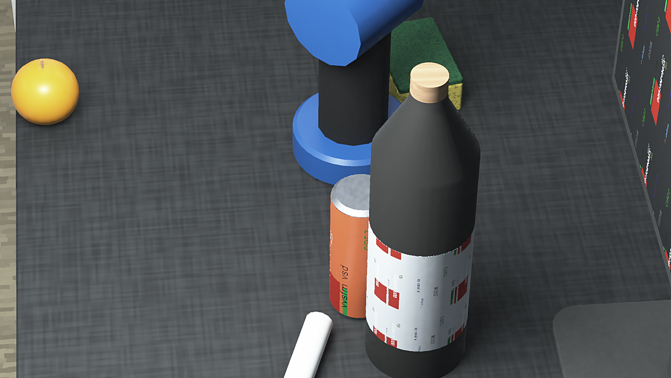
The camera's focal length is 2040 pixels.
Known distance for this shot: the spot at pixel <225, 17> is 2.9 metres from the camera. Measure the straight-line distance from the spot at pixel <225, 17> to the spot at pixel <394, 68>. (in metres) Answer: 0.3
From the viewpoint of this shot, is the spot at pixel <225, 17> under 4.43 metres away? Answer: Yes.
